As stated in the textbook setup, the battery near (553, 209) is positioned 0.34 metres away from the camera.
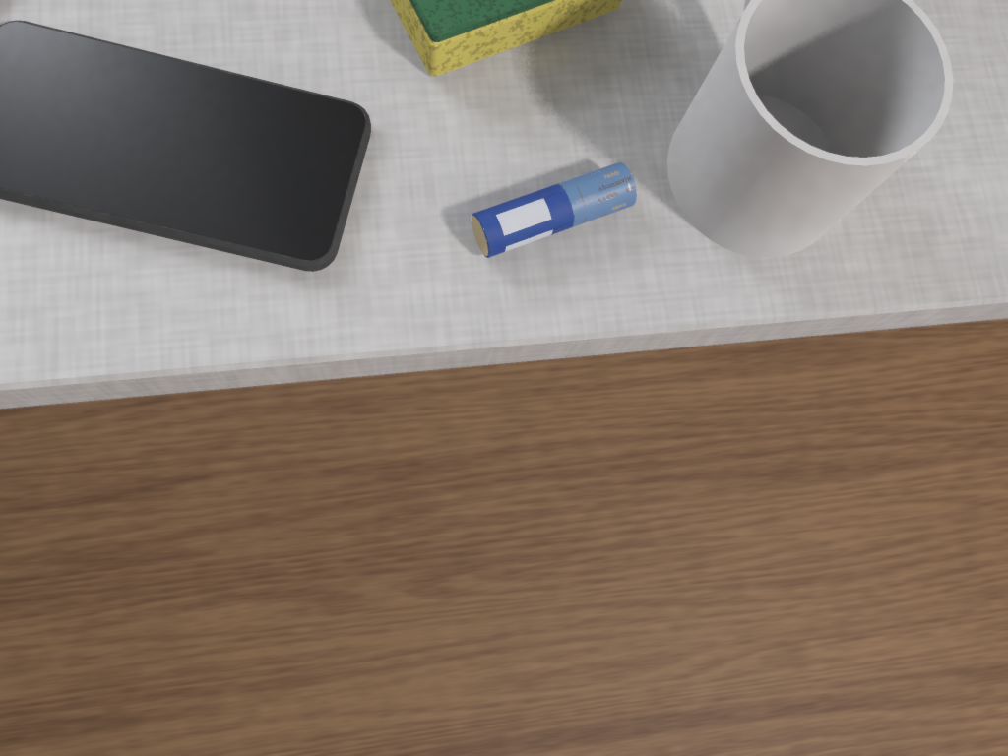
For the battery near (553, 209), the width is 0.018 metres.
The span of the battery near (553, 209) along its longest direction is 0.066 metres.
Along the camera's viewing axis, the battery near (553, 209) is 0.34 metres out.
